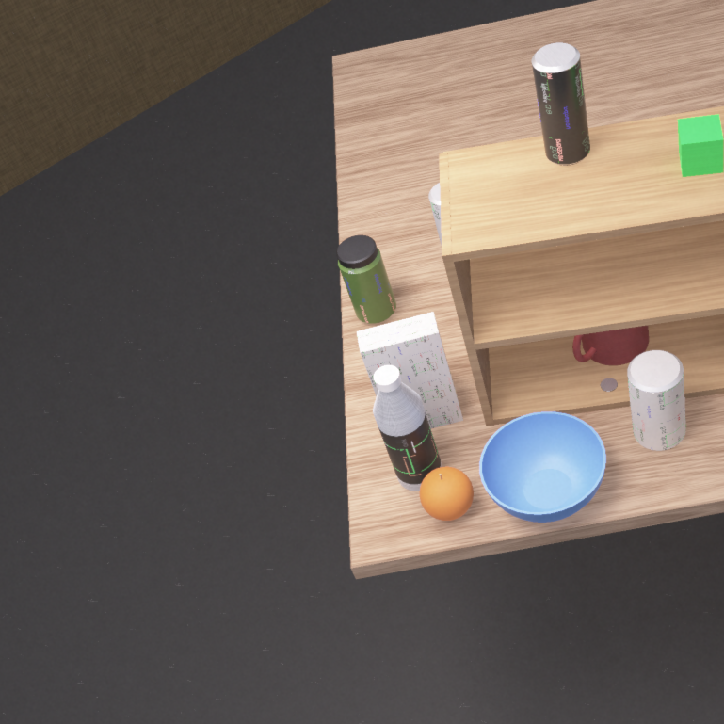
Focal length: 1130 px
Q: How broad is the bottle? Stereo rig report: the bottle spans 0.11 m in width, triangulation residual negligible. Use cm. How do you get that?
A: Actual size: about 11.0 cm, as given
No estimate is needed, so the answer is 11.0 cm.
